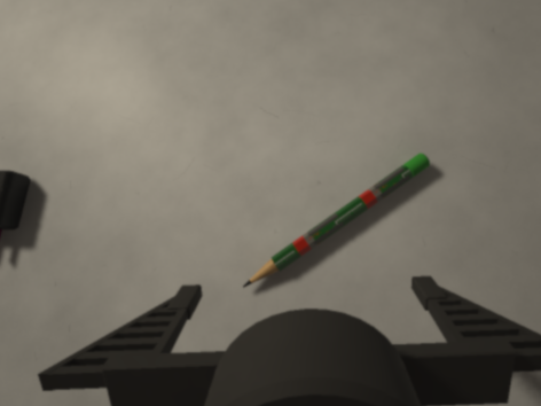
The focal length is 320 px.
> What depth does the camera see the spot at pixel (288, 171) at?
Estimated at 22.8 cm.
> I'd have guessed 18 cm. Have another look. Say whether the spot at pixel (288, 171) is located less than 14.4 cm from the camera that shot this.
nope
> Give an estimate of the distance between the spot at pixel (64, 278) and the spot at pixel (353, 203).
It comes to 20.7 cm.
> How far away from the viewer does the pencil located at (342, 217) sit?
Close to 20.3 cm.
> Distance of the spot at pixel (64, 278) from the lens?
24.5 cm from the camera.
